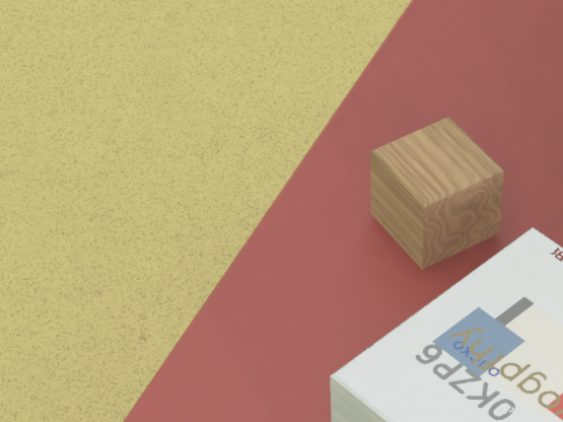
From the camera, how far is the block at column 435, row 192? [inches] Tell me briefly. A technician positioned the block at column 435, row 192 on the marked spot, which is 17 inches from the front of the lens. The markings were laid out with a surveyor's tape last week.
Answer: That's 17 inches.
